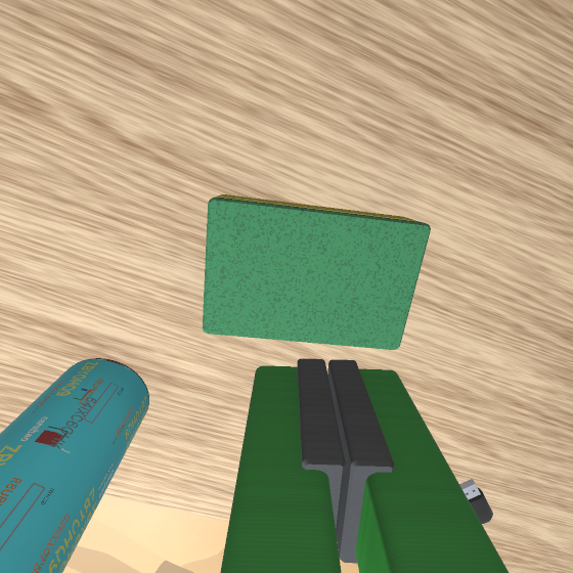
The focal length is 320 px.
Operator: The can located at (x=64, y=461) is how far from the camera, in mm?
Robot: 129 millimetres
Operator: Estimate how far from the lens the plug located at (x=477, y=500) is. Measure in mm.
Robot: 232 millimetres
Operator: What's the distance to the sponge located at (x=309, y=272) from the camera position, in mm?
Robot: 151 millimetres
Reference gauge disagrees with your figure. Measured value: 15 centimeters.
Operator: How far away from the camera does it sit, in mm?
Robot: 150 millimetres
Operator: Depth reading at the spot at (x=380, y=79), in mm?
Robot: 151 millimetres
